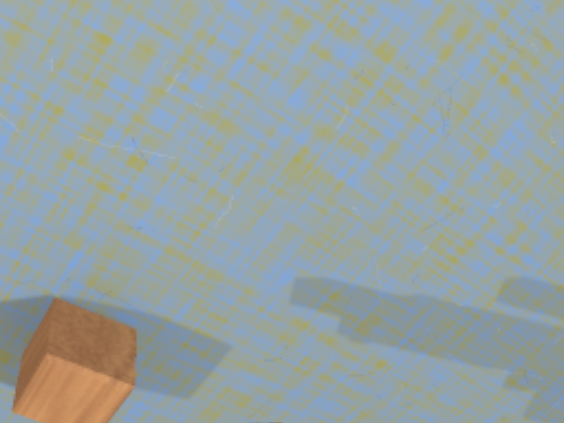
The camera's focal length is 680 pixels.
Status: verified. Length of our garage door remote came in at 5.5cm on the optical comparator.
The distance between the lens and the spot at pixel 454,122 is 18.3cm.
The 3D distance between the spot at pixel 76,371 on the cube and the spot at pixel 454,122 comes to 12.3cm.
